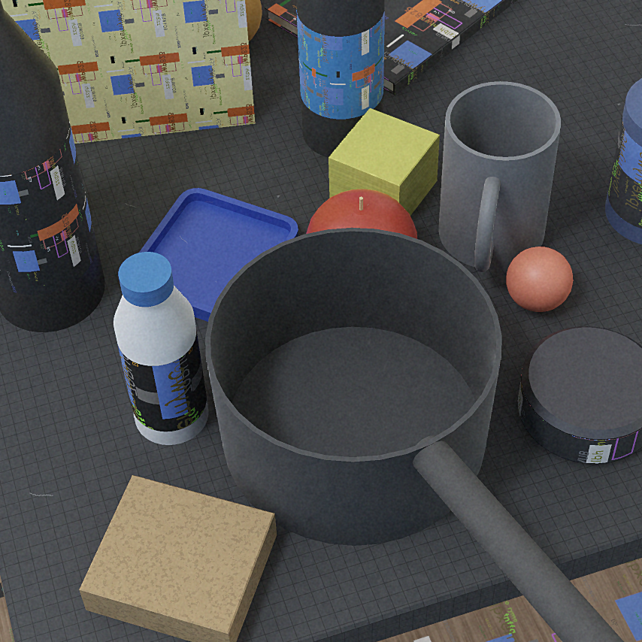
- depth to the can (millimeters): 839
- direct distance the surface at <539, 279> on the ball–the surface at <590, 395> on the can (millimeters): 92
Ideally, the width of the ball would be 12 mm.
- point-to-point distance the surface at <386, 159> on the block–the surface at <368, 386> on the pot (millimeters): 167
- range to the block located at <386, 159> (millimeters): 957
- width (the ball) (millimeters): 42
